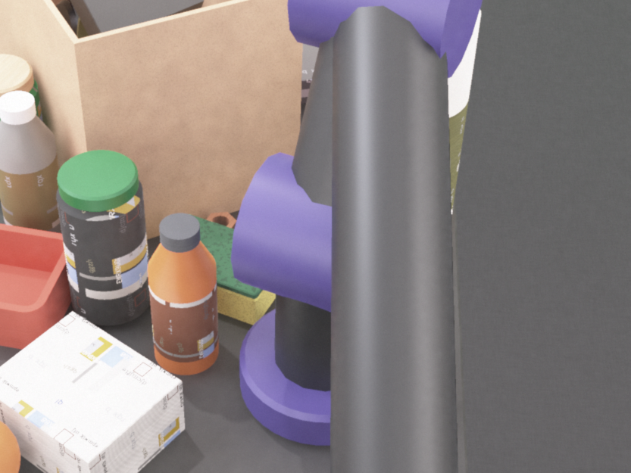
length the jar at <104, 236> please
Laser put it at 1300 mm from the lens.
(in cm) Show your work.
Depth = 130.0 cm (given)
Edges: (93, 151), (118, 324)
Apparent span = √((118 - 93)² + (324 - 151)²) = 175 px
Focal length ≈ 1170 px
Physical span = depth · apparent span / focal length = 130.0 · 175 / 1170 = 19.4 cm
